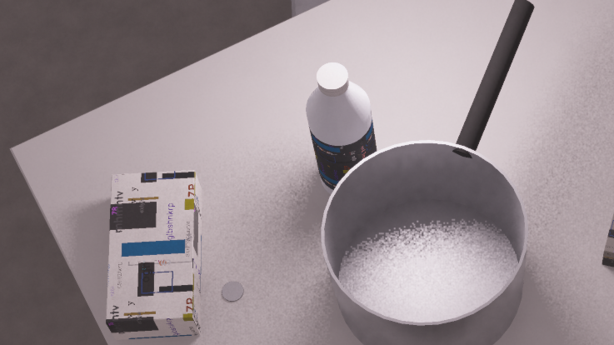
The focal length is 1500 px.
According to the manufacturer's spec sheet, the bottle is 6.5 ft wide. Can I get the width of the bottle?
I think there's been a mix-up: it looks like 0.2 ft, not 6.5 ft.

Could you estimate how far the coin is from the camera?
5.1 ft, roughly.

